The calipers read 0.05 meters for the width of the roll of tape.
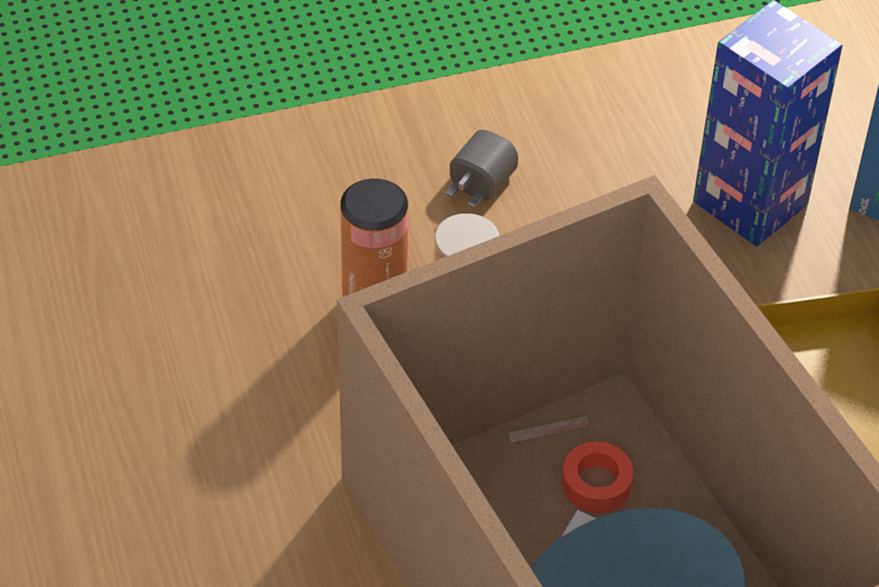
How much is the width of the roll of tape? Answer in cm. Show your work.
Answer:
Physical size ≈ 5.0 cm (as stated)
There's nothing to calculate: the width is 5.0 cm.
